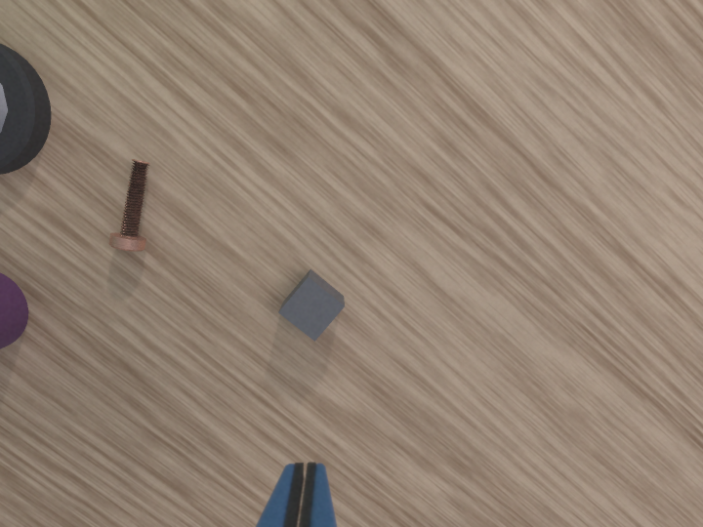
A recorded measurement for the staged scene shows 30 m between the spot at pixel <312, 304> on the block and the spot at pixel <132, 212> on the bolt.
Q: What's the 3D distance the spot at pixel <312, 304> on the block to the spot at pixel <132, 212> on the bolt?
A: Roughly 0.138 m. The 30 m figure must have the wrong number or unit.
